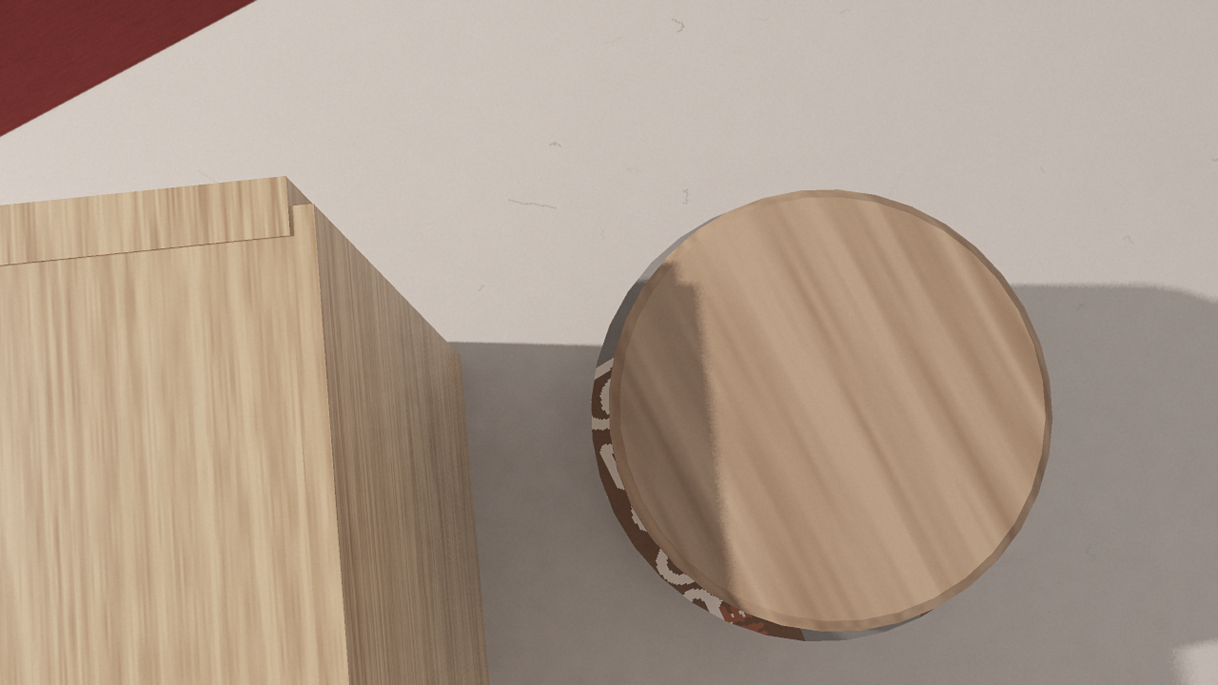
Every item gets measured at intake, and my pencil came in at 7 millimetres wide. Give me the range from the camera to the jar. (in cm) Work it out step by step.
Real span ≈ 8.5 cm
Opposite edges: (625, 532), (1017, 296)
Span in the image = sqrt((1017 - 625)^2 + (532 - 296)^2) = 458 px
Focal length ≈ 1240 px
Depth = focal length * real span / span in the image = 1240 * 8.5 / 458 = 23.0 cm
